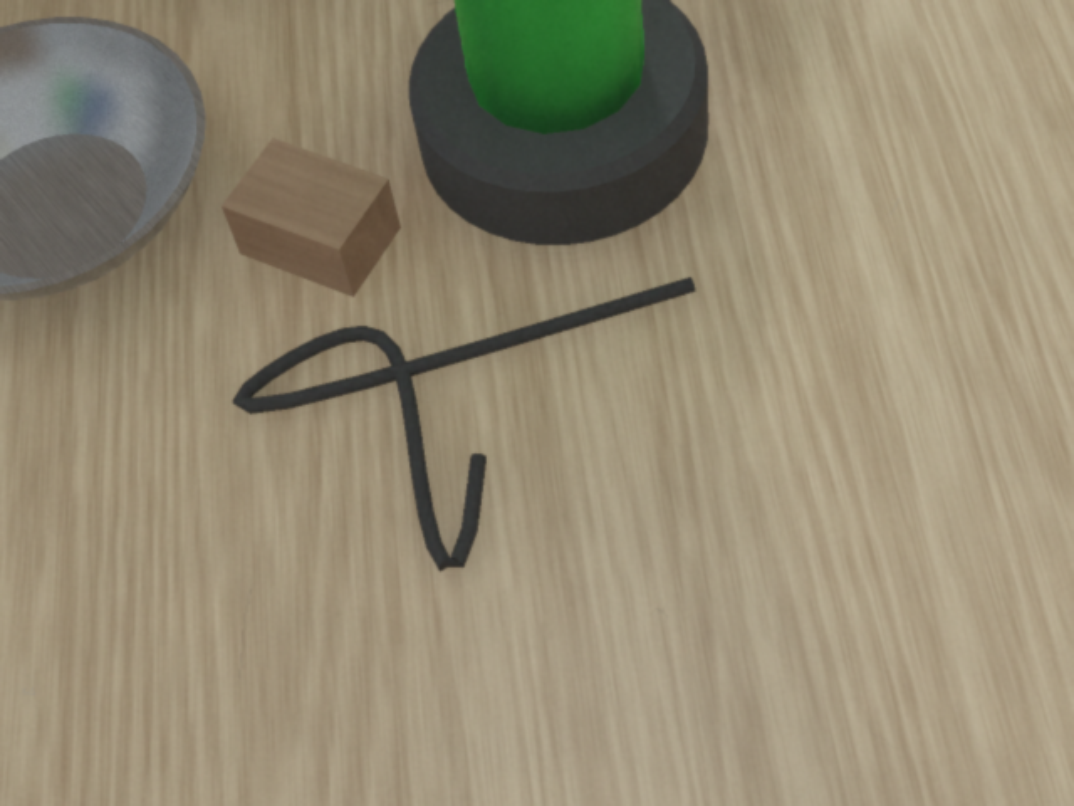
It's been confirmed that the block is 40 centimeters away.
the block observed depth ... 40 centimeters
